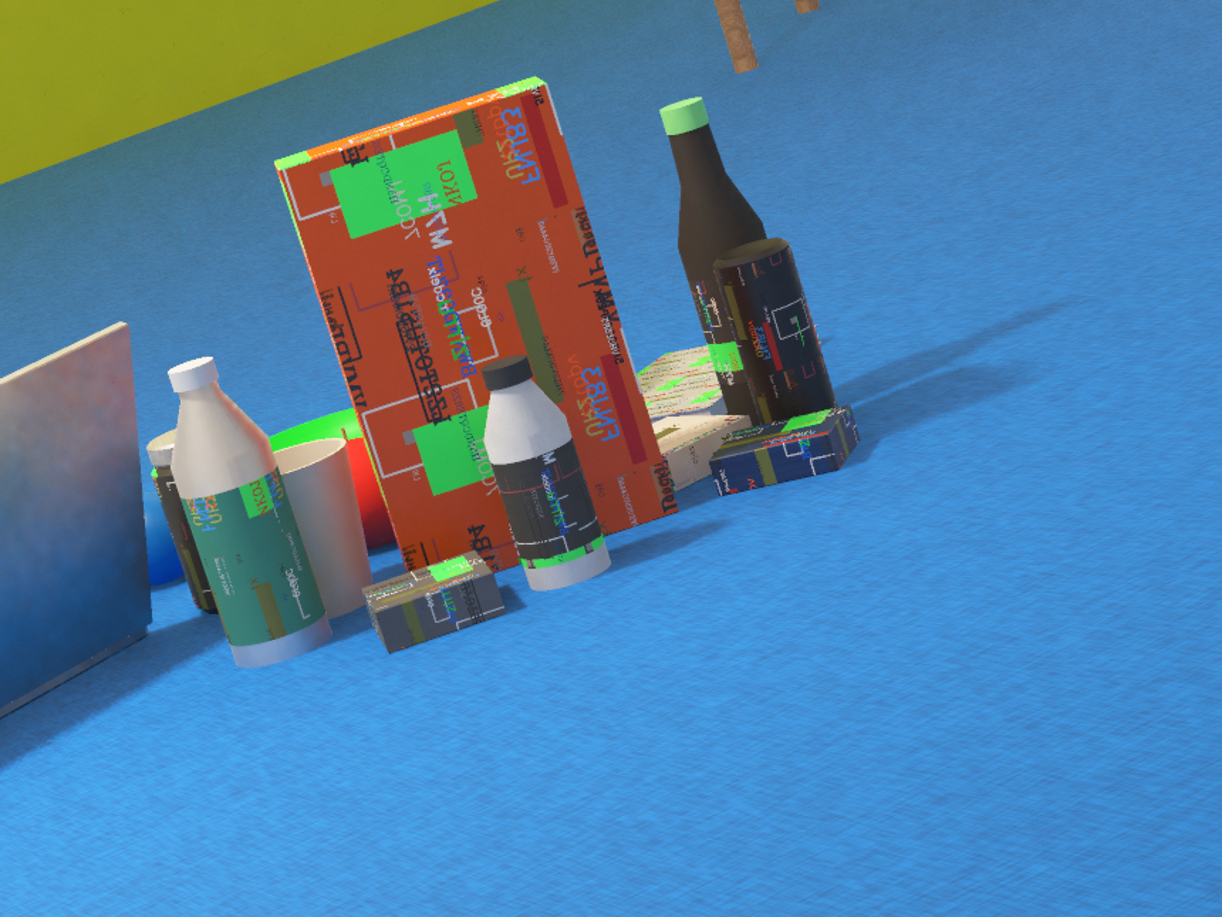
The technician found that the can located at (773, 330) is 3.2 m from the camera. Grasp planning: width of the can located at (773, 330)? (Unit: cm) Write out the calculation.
Depth = 320.0 cm (your figure)
Edges: (737, 342), (811, 319)
Apparent span = √((811 - 737)² + (342 - 319)²) = 77 px
Focal length ≈ 3890 px
Actual span = depth × apparent span / focal length = 320.0 × 77 / 3890 = 6.3 cm
